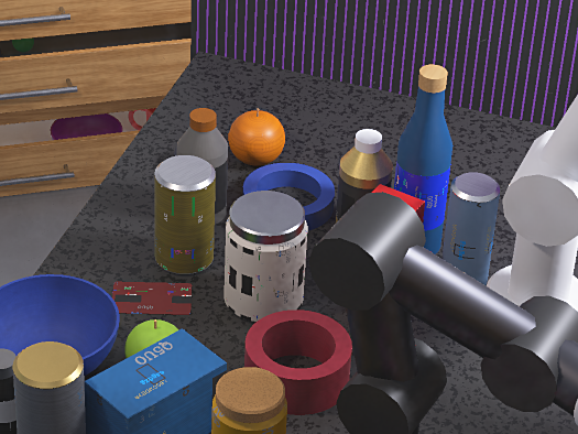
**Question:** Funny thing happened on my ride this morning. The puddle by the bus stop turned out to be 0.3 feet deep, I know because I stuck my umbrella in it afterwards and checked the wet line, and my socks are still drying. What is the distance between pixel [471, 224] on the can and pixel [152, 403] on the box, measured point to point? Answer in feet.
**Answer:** The vector from pixel [471, 224] on the can to pixel [152, 403] on the box has a length of 1.4 feet.

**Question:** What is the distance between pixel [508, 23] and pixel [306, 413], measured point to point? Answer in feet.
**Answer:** Between pixel [508, 23] and pixel [306, 413], the distance is 2.1 feet.

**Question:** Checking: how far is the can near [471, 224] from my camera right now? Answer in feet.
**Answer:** The camera is separated from the can near [471, 224] by 6.2 feet.

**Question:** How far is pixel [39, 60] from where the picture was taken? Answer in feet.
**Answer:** The range from the camera to pixel [39, 60] is 9.9 feet.

